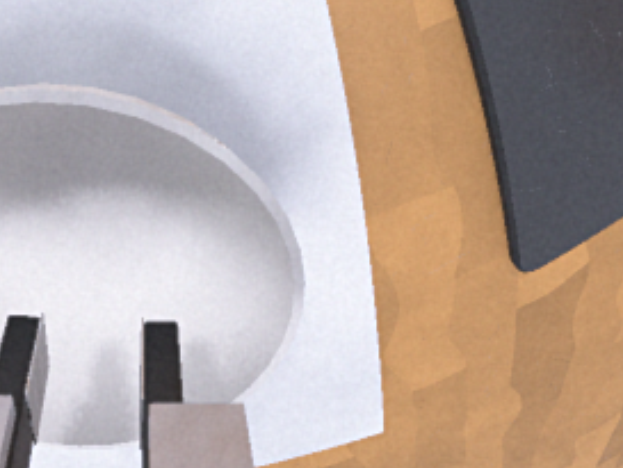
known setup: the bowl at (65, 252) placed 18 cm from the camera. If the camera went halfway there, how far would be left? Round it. 9 cm
